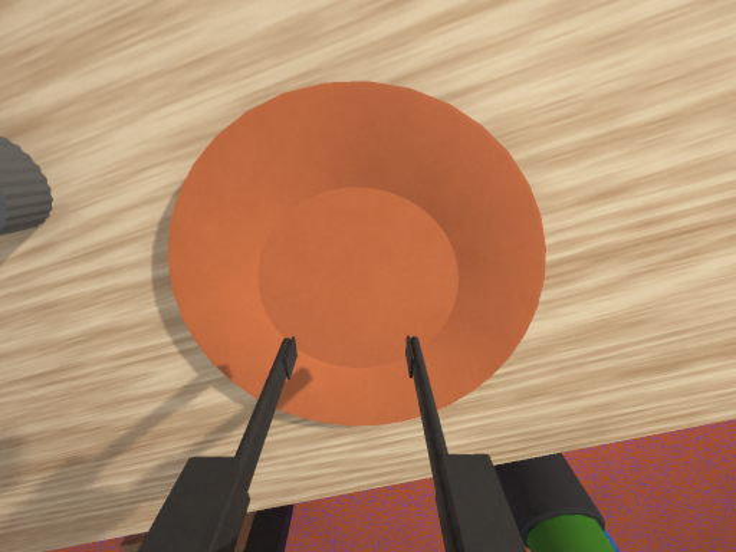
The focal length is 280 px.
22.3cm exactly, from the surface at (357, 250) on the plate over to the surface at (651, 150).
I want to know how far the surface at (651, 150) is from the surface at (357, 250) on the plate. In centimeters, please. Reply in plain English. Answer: 22.3cm
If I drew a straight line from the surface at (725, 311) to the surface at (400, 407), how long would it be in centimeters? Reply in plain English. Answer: I get 30.8cm.
